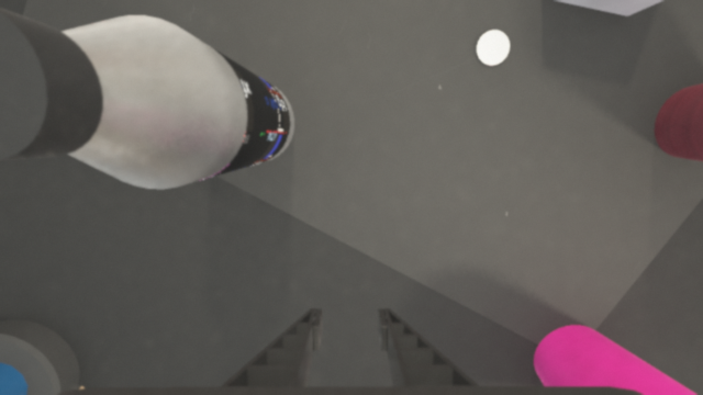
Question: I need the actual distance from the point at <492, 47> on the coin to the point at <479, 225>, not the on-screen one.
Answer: 12.8 centimeters

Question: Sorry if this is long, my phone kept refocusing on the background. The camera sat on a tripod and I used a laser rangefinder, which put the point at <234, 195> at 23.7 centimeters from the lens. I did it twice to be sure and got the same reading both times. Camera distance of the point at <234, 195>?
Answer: You said it's 23.7 centimeters.

